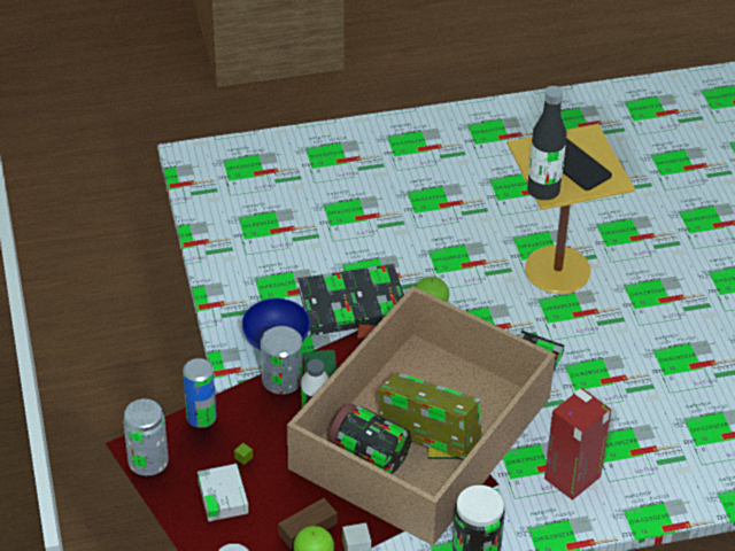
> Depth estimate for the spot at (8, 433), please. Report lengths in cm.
430 centimeters
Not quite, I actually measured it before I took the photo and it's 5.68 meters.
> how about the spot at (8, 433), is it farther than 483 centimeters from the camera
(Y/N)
Y
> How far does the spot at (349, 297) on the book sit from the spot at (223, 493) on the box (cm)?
68 centimeters
